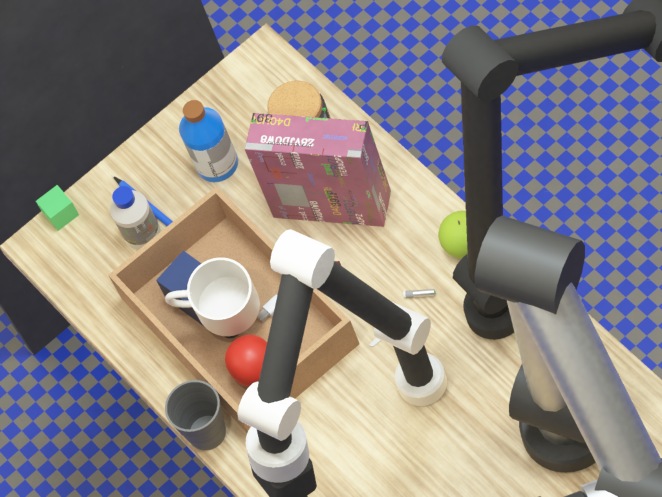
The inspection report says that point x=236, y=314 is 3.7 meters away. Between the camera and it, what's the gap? 3.7 meters.
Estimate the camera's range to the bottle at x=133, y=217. 3.87 meters.
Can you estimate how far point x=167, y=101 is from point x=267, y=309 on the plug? 0.82 meters.
